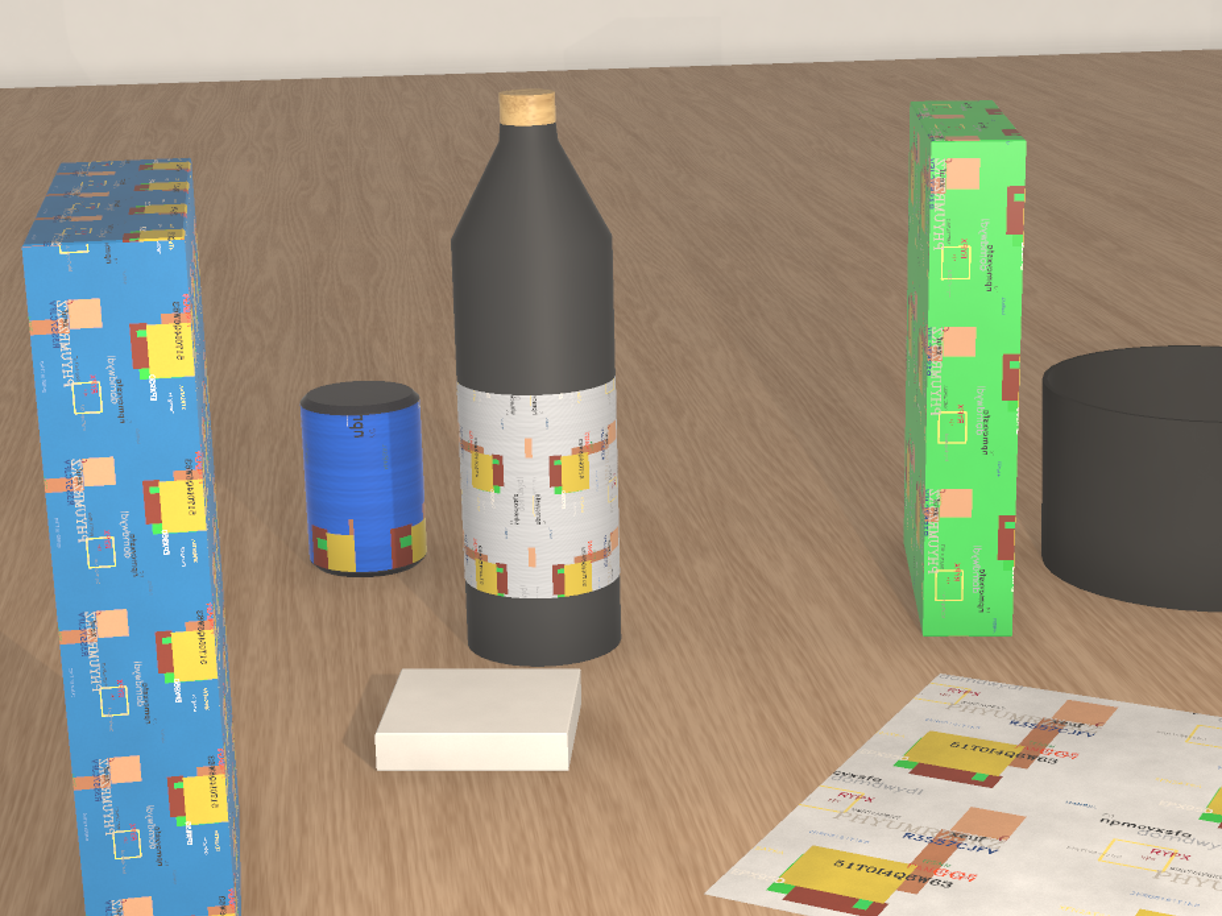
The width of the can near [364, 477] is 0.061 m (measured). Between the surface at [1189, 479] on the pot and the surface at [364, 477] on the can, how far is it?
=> about 0.417 m
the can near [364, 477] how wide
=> 0.061 m
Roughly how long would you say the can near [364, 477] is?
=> about 0.104 m
